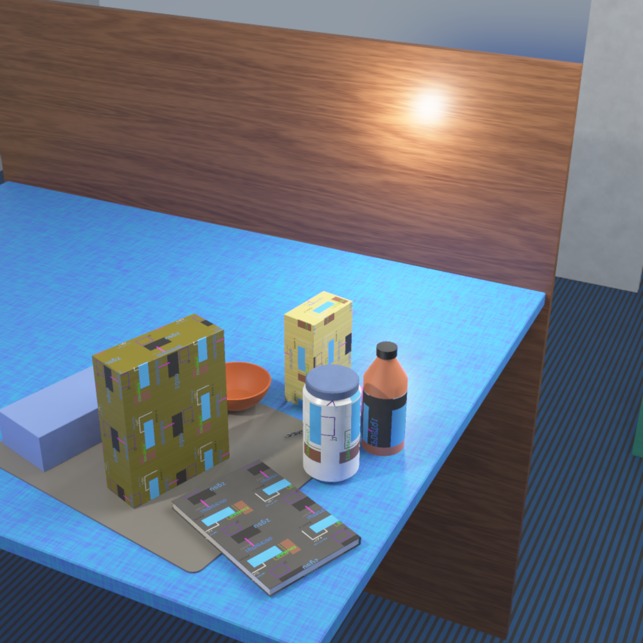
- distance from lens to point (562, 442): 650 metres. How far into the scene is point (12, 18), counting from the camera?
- around 2.22 metres
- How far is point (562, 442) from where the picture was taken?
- 650 metres can't be right. It looks like about 3.07 metres.
